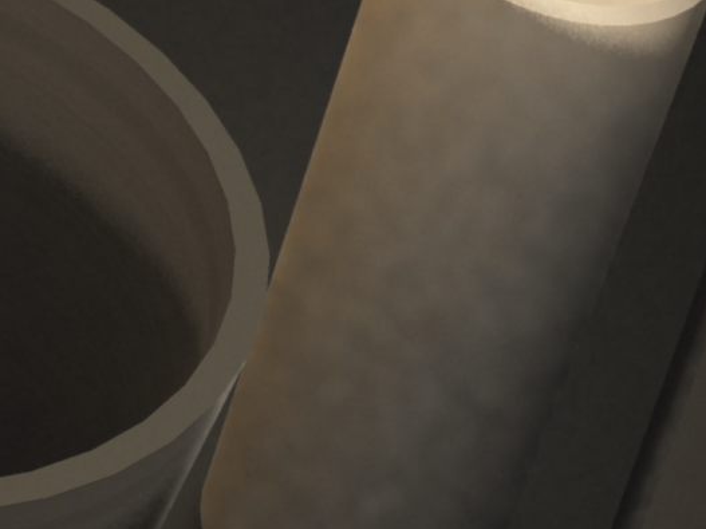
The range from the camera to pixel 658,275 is 63.7 centimetres.
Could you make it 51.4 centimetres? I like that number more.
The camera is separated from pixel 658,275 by 63.7 centimetres.
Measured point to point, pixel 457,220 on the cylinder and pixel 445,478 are 3.5 centimetres apart.
